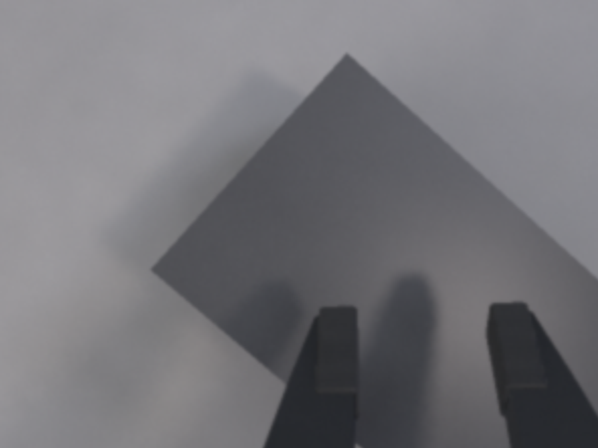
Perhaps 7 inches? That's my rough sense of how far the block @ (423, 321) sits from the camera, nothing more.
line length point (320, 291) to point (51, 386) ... 4 inches
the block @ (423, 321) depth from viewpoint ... 6 inches
